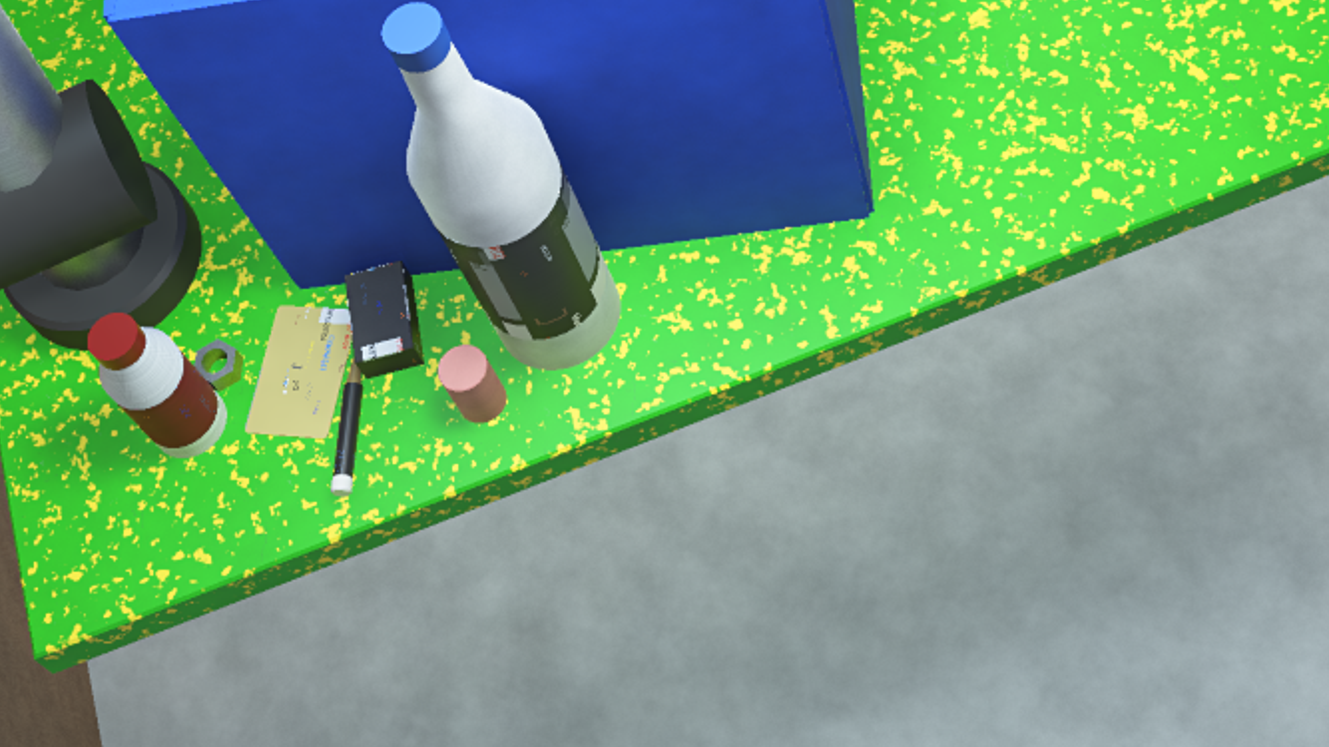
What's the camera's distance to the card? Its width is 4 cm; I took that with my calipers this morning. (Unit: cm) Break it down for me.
True span ≈ 4.0 cm (your figure)
Edges: (263, 362), (341, 382)
Apparent span = sqrt((341 - 263)^2 + (382 - 362)^2) = 81 px
Focal length ≈ 2170 px
Distance from the camera = focal length * true span / apparent span = 2170 * 4.0 / 81 = 107.2 cm
